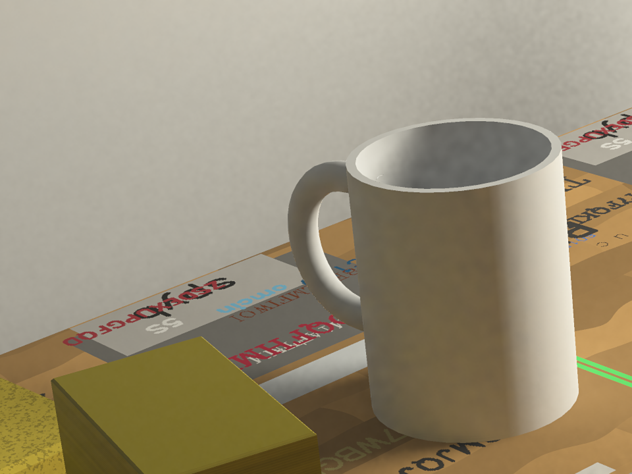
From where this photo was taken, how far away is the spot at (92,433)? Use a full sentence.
The distance from the camera to the spot at (92,433) is 21.7 inches.
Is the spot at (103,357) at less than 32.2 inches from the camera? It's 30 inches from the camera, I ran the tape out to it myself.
yes
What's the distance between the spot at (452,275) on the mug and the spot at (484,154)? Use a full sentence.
Taking depth into account, the spot at (452,275) on the mug and the spot at (484,154) are 2.5 inches apart.
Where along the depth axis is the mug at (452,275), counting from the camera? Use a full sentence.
The camera sees the mug at (452,275) at a depth of 25.7 inches.
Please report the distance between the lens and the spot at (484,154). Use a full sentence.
In camera coordinates, the spot at (484,154) has a depth of 27.7 inches.
